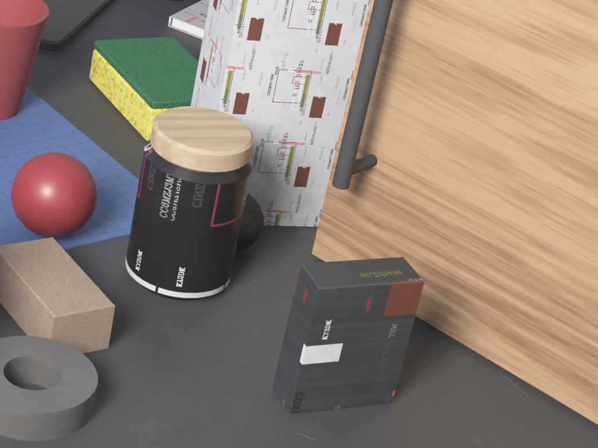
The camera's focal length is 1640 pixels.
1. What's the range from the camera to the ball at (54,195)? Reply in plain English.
The z-distance from the camera to the ball at (54,195) is 1021 mm.
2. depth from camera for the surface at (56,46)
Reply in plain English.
The surface at (56,46) is at a depth of 1301 mm.
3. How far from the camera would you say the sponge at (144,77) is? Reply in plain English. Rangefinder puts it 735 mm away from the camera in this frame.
The distance between the lens and the sponge at (144,77) is 735 mm.
